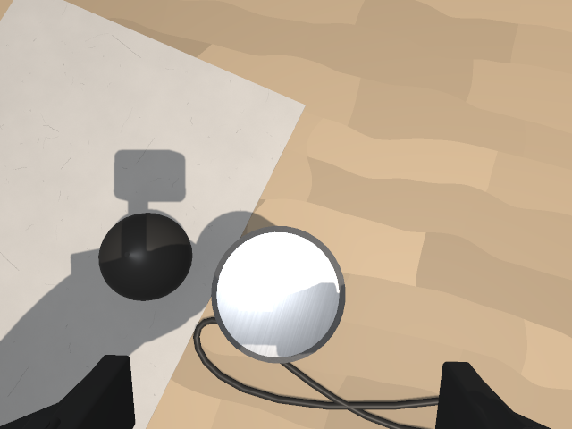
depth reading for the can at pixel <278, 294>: 19.2 cm
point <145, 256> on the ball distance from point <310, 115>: 18.5 cm
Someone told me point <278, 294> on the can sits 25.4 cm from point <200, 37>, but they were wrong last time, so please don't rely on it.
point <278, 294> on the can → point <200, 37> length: 26.7 cm
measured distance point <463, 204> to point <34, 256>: 37.4 cm
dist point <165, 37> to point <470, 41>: 28.5 cm
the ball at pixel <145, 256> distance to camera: 24.2 cm
